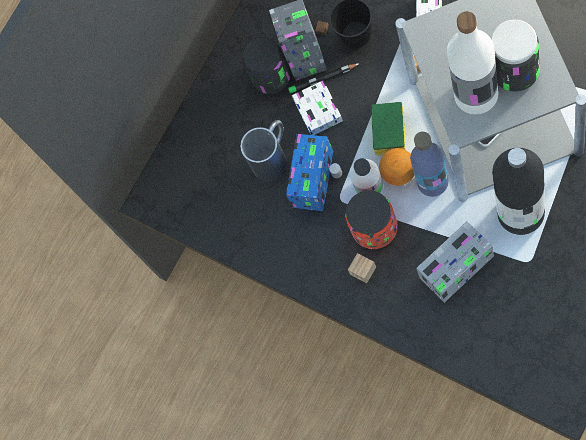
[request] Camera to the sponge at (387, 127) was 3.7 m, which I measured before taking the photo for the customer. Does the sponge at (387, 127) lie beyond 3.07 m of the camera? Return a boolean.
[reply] true
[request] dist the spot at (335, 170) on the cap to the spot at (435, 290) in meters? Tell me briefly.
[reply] Straight line: 0.41 m.
